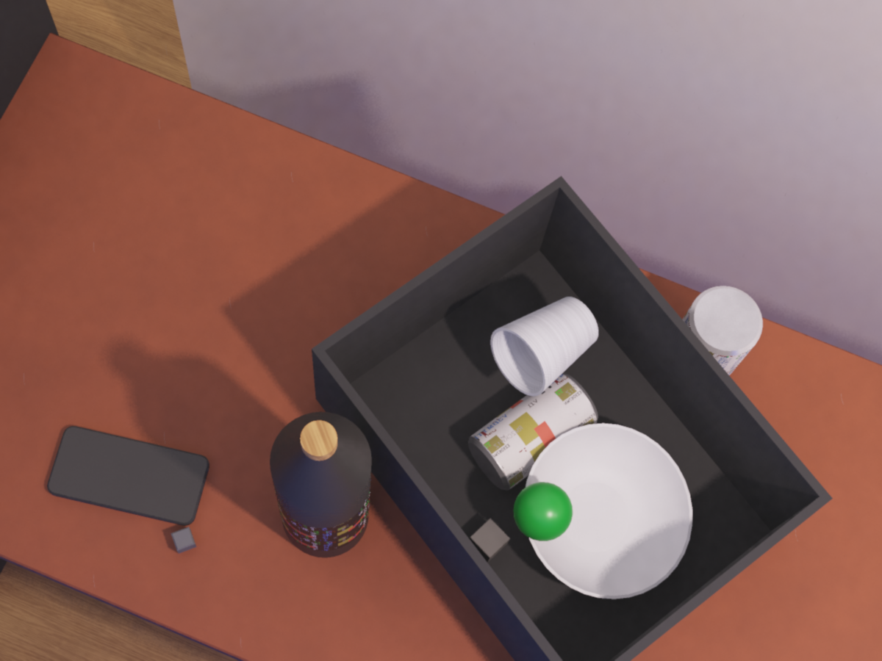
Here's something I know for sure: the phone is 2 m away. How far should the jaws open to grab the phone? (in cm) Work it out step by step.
Depth ≈ 200.0 cm (as stated)
Edge pixels: (120, 511), (136, 440)
Size in the image = √((136 - 120)² + (511 - 440)²) = 73 px
Focal length ≈ 1490 px
Actual size = depth · size in the image / focal length = 200.0 · 73 / 1490 = 9.8 cm
